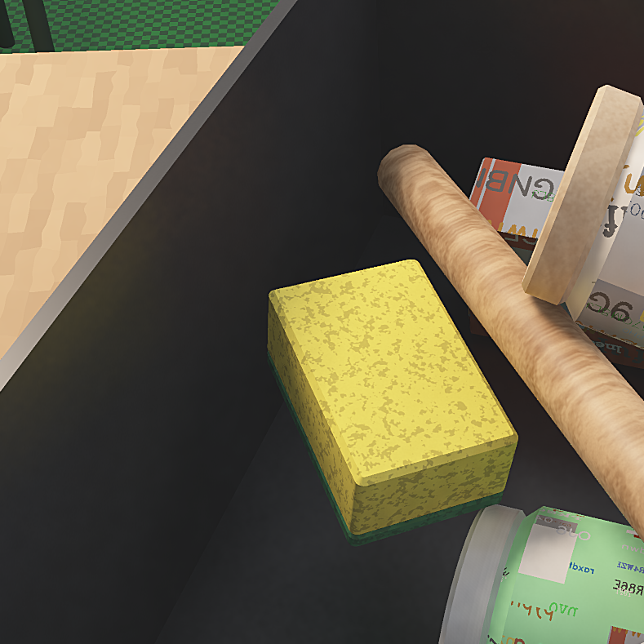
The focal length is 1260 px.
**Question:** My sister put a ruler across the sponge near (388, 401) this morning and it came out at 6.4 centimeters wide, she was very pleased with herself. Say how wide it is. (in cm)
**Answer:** 6.4 centimeters.

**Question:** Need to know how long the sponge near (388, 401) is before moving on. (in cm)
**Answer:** 9.2 centimeters.

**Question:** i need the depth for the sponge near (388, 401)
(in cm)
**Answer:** 40.3 centimeters.

